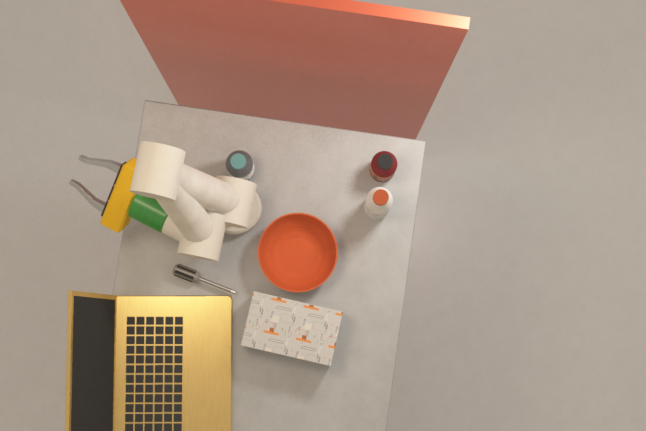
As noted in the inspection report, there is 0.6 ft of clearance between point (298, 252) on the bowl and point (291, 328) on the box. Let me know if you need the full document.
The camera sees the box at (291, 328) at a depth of 8.4 ft.
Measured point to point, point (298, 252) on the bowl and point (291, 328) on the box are 0.6 ft apart.
